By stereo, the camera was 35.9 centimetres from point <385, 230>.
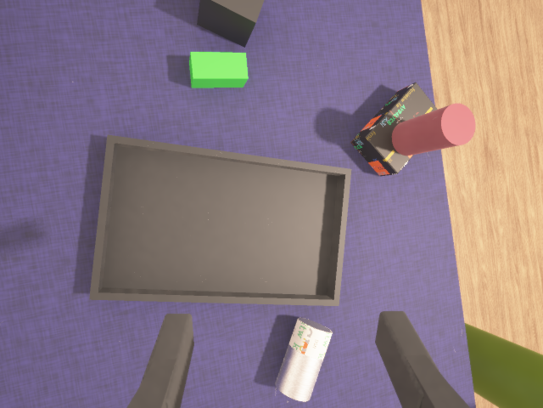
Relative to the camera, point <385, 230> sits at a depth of 35.9 centimetres.
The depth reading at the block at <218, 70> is 28.9 centimetres.
